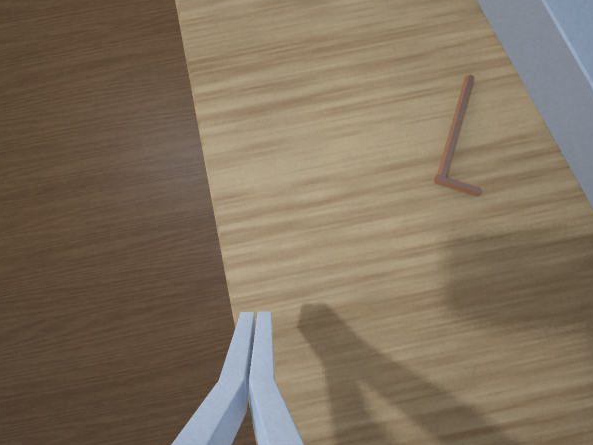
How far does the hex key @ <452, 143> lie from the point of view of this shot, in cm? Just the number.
16.9

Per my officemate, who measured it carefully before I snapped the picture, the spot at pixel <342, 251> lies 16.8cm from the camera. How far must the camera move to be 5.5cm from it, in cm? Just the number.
11.3

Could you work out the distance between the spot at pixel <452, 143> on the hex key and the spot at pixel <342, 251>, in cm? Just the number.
7.3

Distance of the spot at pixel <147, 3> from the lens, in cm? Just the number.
115.6

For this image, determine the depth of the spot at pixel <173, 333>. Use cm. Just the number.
107.1

